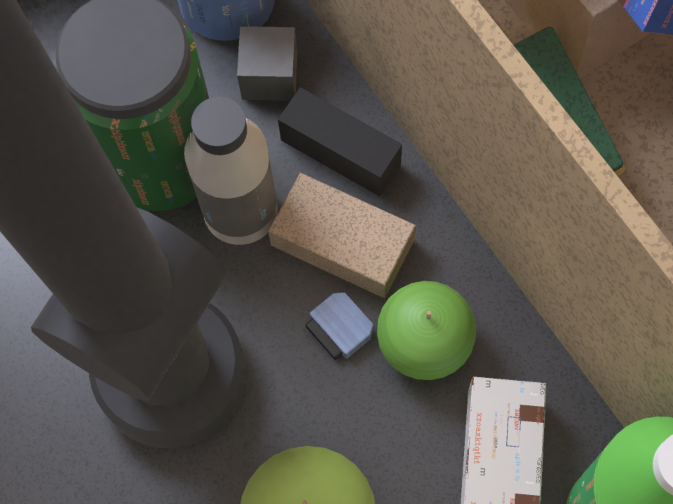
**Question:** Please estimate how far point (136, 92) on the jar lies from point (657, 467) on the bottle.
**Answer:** 339 mm

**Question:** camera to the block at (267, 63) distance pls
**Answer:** 880 mm

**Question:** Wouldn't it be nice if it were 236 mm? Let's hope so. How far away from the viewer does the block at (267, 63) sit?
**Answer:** 880 mm

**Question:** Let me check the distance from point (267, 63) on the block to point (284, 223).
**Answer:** 109 mm

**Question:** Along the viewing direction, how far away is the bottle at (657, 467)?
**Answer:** 644 mm

